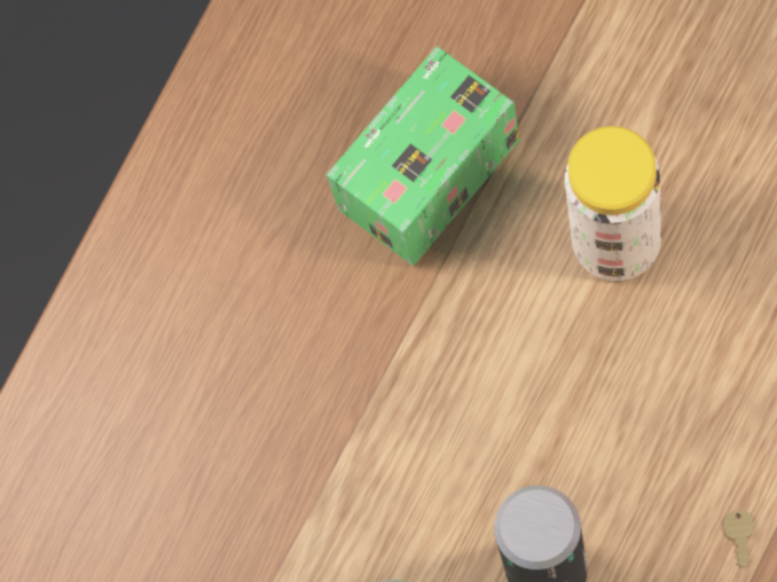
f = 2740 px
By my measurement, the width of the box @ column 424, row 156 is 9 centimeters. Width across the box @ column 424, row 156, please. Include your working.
True size = 9.0 cm (from the question)
No estimate is needed, so the answer is 9.0 cm.
